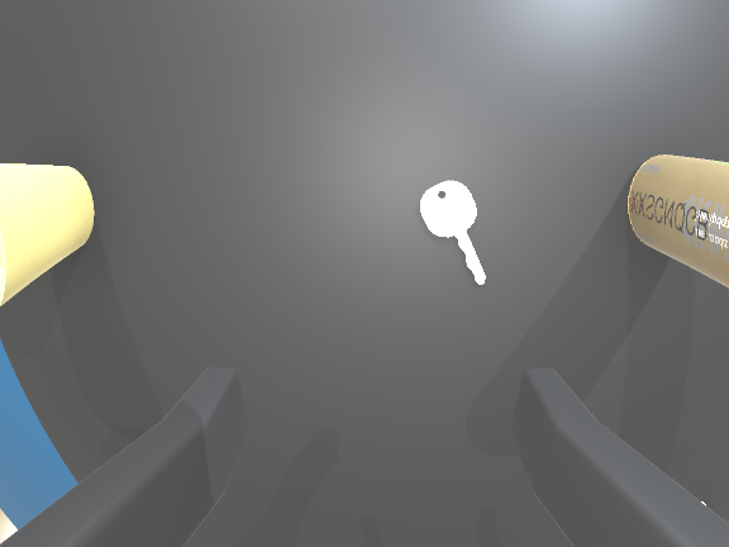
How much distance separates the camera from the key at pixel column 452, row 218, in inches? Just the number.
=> 7.1
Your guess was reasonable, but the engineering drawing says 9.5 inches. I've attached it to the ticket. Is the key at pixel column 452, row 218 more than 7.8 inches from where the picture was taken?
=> Yes.
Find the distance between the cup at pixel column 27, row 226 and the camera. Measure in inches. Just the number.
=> 7.2
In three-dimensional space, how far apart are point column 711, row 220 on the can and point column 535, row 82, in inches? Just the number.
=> 5.4
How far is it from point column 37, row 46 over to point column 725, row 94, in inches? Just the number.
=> 23.4
